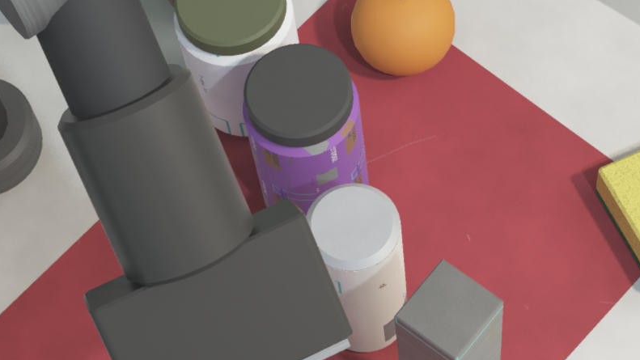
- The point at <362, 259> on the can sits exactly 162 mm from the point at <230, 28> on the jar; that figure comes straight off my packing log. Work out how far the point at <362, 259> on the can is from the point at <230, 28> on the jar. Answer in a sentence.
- I get 162 mm.
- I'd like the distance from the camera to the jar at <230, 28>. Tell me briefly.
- 886 mm from the camera.
